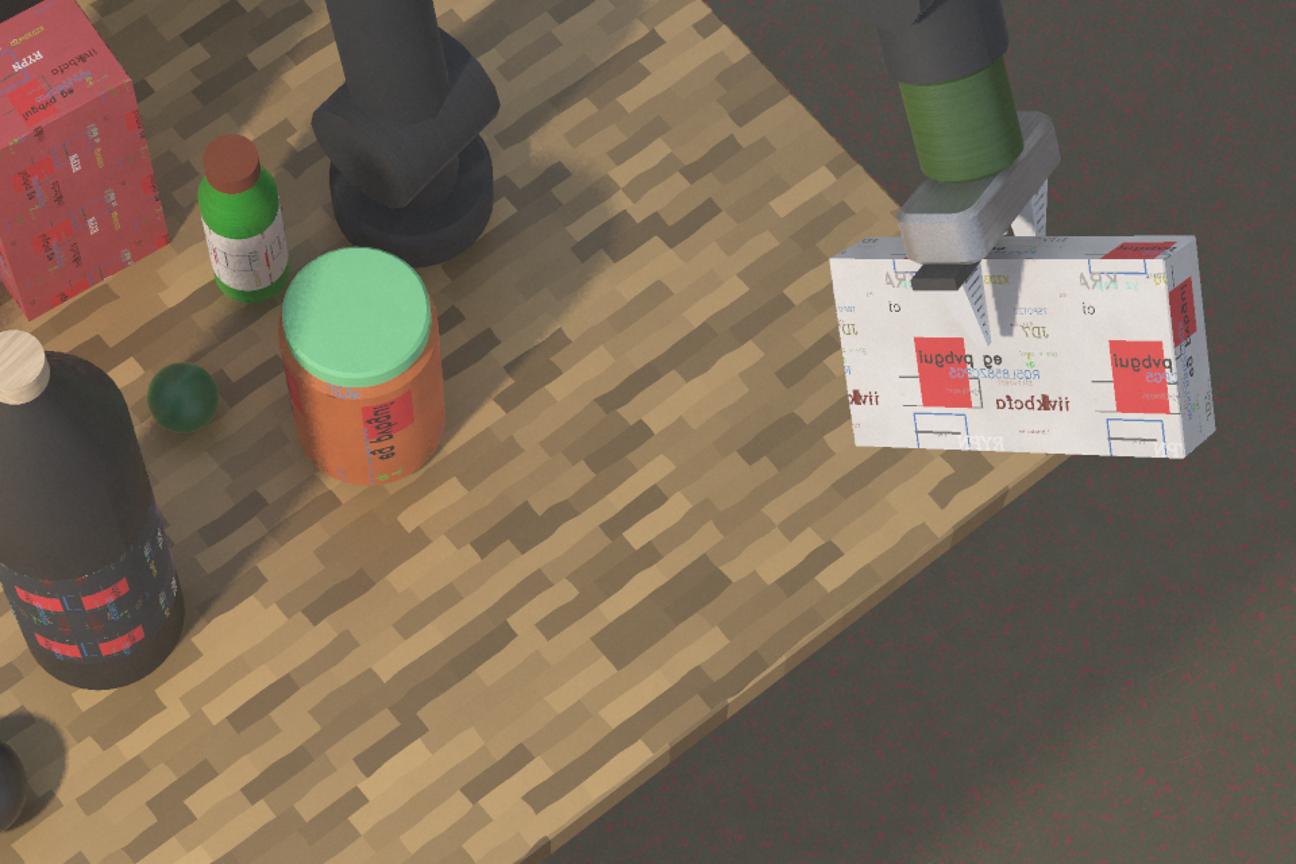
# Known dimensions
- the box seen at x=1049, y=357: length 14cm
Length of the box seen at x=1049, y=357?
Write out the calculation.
True size ≈ 14.0 cm, as given
There's nothing to calculate: the length is 14.0 cm.
